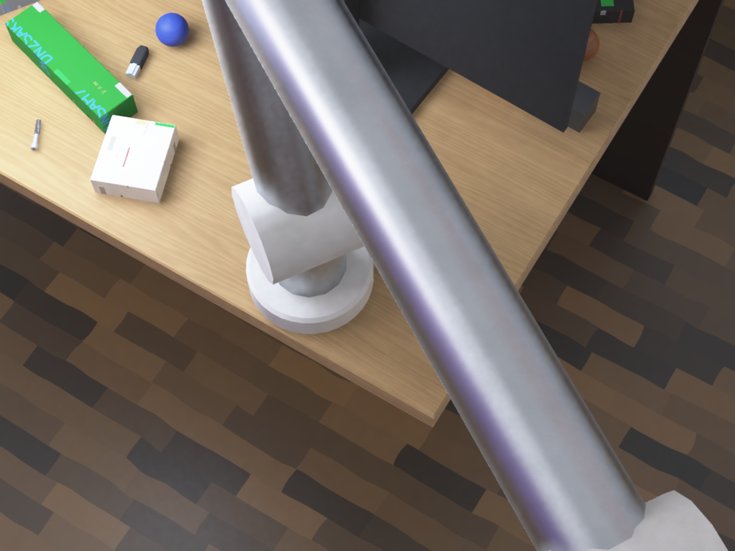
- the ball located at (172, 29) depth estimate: 4.9 ft.
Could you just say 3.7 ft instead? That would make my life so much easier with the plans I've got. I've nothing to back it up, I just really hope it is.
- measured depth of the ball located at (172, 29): 4.9 ft.
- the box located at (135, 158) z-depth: 4.7 ft.
